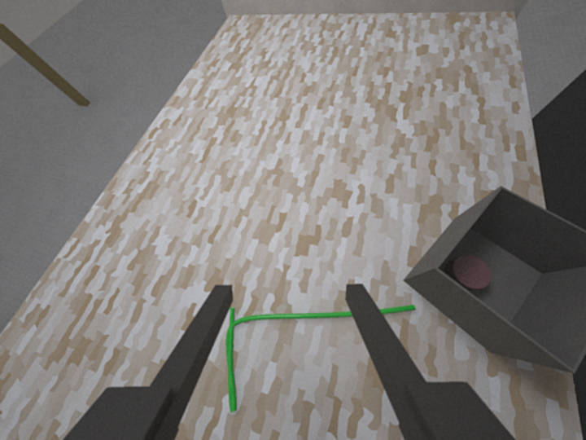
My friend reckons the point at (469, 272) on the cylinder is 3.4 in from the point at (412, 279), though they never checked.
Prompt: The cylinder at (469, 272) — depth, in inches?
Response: 9.4 in.

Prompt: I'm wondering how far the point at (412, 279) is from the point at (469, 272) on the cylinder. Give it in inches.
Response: 2.5 in.

